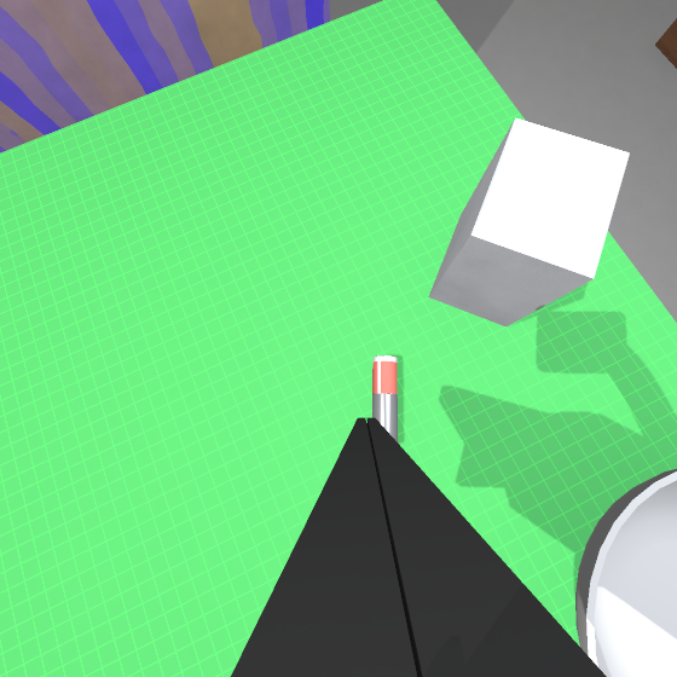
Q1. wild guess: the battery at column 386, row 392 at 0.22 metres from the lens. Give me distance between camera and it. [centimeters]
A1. 18.4 cm.

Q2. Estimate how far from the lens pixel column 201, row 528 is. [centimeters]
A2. 18.5 cm.

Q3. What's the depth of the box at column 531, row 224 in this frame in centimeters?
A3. 13.6 cm.

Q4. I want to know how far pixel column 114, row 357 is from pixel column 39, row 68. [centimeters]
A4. 42.5 cm.

